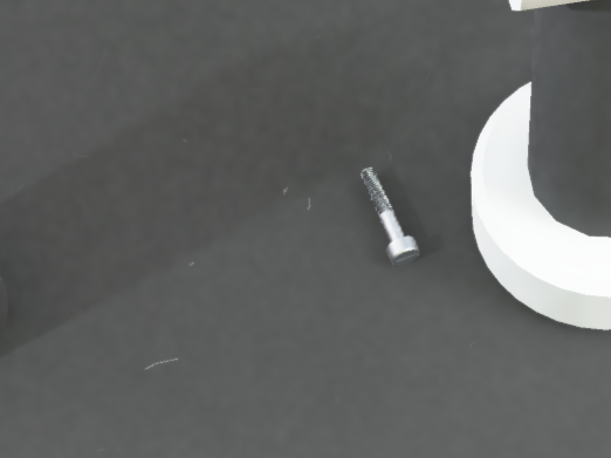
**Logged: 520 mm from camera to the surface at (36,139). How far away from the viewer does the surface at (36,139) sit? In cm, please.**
52

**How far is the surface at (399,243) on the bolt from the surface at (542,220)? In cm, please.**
5.6

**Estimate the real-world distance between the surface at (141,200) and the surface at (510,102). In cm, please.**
14.9

